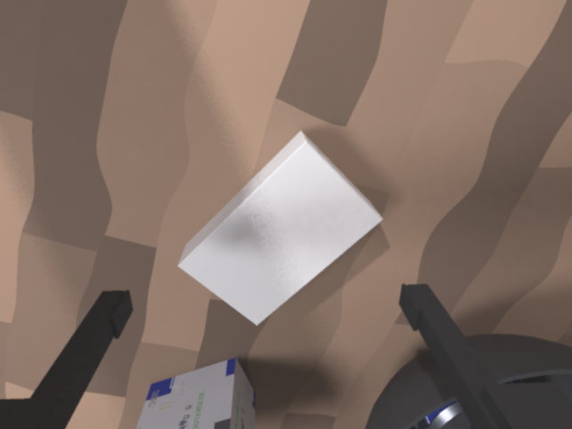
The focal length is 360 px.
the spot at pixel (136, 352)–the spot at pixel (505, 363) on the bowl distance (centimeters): 23
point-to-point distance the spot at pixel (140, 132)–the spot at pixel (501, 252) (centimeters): 23
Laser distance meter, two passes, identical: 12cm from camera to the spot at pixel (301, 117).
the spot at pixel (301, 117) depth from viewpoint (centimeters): 12
